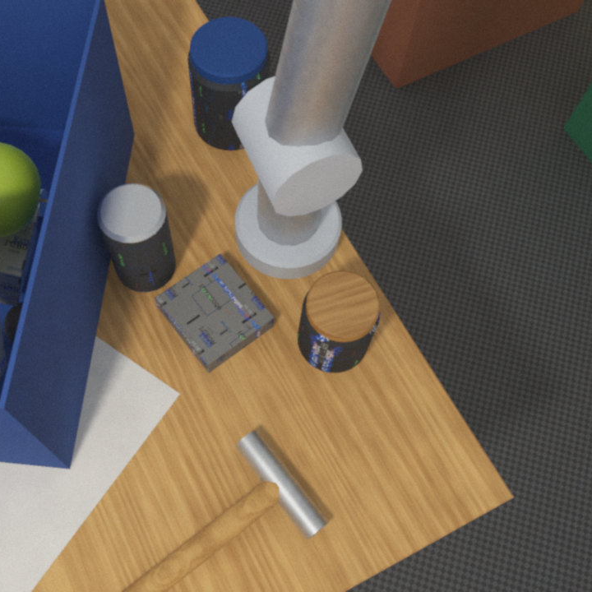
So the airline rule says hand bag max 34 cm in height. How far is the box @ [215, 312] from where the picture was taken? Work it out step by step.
True size ≈ 8.7 cm
Edge pixels: (181, 337), (247, 286)
Size in the image = √((247 − 181)² + (337 − 286)²) = 83 px
Focal length ≈ 750 px
Depth = focal length × true size ÷ size in the image = 750 × 8.7 ÷ 83 = 78.6 cm
